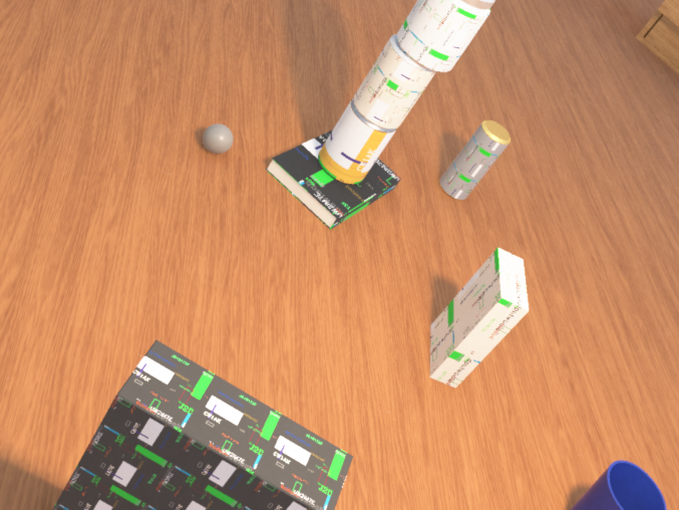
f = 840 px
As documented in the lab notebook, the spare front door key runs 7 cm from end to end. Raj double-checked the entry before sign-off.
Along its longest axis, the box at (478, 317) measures 17.6 cm.
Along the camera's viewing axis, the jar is 102.2 cm out.
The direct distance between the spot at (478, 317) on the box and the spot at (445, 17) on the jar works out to 36.2 cm.
